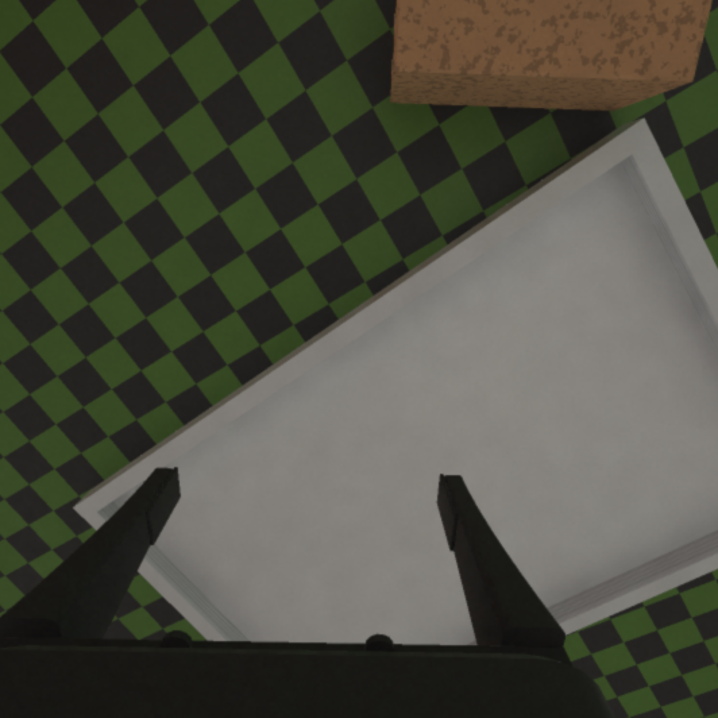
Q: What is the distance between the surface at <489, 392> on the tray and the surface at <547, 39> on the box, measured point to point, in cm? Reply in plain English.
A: Between the surface at <489, 392> on the tray and the surface at <547, 39> on the box, the distance is 12.2 cm.
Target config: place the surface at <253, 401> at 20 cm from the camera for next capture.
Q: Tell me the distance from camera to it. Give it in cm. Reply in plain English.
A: Along the camera's viewing axis, the surface at <253, 401> is 19 cm out.
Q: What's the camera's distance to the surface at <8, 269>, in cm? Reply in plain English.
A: The surface at <8, 269> is at a depth of 19 cm.
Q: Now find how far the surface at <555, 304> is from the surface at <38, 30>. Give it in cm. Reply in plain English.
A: Straight-line distance, the surface at <38, 30> to the surface at <555, 304>: 21.1 cm.
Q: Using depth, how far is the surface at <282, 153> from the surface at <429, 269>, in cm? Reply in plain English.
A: Straight-line distance, the surface at <282, 153> to the surface at <429, 269>: 6.9 cm.
